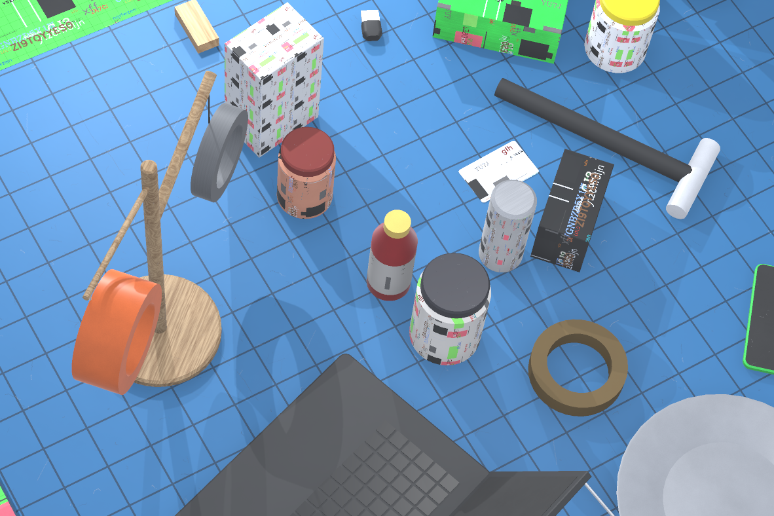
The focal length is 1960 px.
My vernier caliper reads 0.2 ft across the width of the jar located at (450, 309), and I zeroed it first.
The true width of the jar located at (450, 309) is 0.2 ft.
